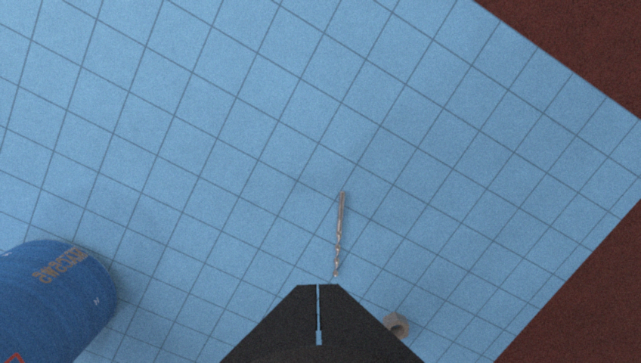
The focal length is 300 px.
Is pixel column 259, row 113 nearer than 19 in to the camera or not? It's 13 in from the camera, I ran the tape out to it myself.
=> Yes.
